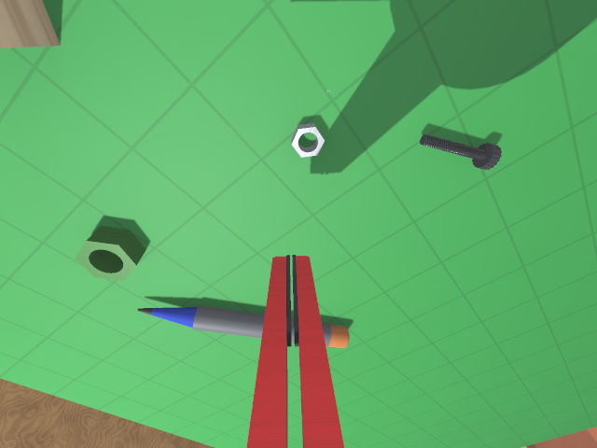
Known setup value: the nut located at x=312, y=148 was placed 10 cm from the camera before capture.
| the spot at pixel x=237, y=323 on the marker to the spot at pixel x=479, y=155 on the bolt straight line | 13.1 cm. |
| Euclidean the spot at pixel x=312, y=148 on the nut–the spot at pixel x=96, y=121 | 7.4 cm. |
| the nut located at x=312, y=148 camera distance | 10 cm. |
